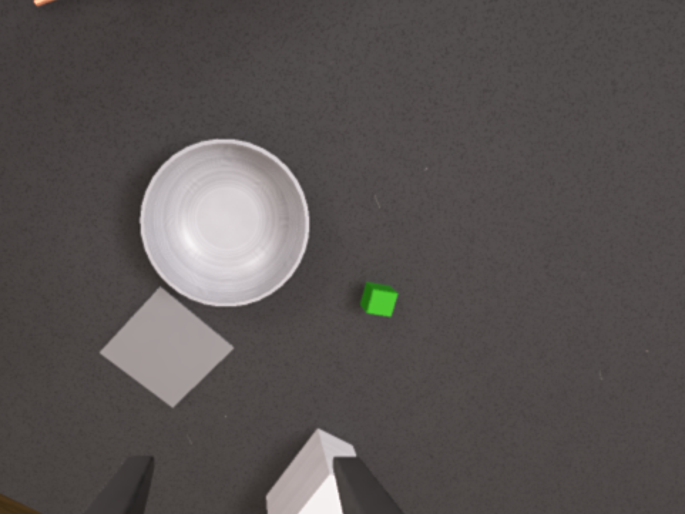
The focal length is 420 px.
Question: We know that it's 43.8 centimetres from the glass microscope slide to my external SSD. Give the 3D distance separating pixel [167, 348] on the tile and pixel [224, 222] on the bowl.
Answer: roughly 14.7 centimetres

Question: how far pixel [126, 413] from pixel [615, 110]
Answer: roughly 56.6 centimetres

